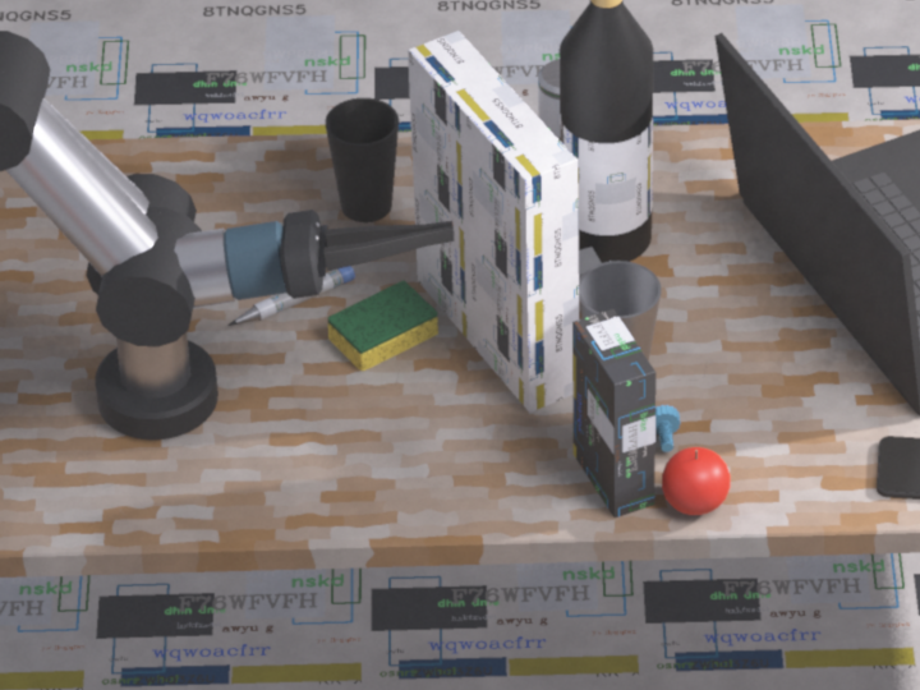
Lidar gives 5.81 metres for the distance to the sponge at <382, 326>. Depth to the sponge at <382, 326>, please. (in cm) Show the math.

Depth ≈ 581.0 cm (from the question)
No estimate is needed, so the answer is 581.0 cm.
